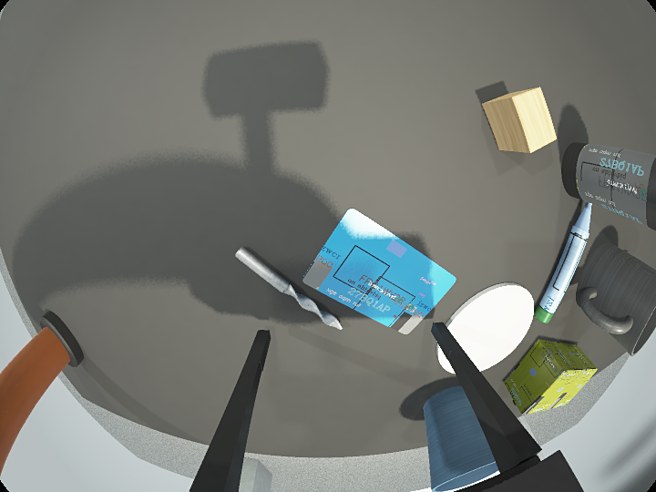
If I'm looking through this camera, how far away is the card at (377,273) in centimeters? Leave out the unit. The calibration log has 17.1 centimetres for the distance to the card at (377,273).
17.1
